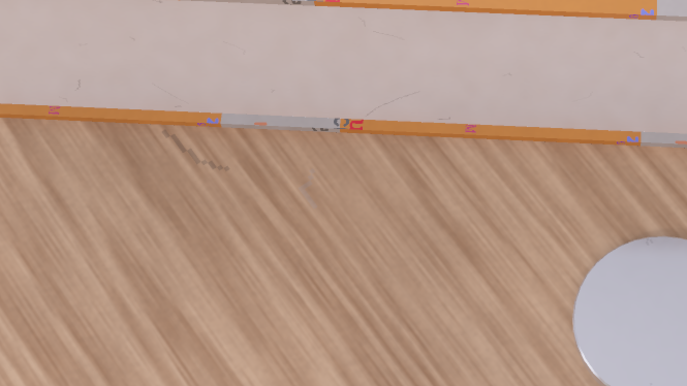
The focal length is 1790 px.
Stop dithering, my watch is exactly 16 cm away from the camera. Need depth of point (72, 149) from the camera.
About 23 cm.
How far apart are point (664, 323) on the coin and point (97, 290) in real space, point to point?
About 7 cm.
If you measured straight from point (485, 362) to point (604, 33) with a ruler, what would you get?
About 4 cm.
